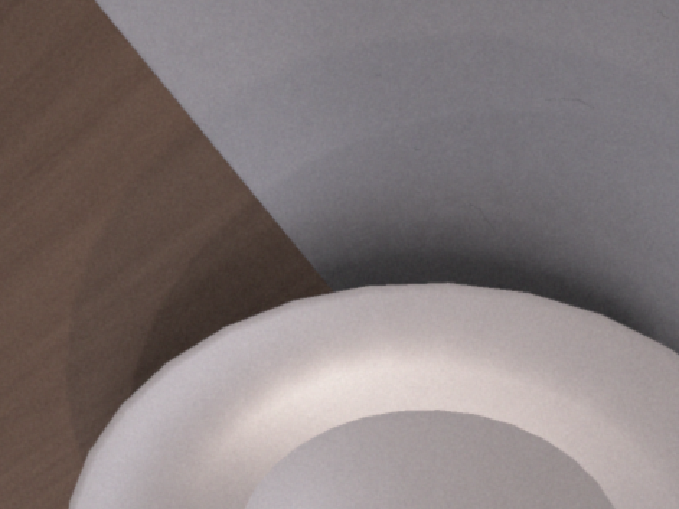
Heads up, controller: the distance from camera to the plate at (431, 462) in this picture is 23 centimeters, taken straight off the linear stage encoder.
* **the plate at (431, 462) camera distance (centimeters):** 23
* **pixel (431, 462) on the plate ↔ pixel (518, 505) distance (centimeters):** 3.8
